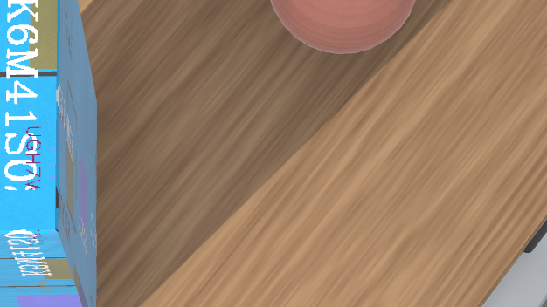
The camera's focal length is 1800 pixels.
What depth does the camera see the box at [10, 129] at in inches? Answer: Roughly 19.4 in.
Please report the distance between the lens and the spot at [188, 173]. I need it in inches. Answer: About 26.8 in.
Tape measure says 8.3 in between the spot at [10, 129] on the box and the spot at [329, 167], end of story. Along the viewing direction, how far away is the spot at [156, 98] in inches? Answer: 27 in from the camera.
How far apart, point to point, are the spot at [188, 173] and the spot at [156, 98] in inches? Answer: 1.3 in
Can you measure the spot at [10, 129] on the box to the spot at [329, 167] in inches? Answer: I get 8.3 in.
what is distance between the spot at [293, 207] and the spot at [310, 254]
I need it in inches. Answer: Straight line: 0.8 in.
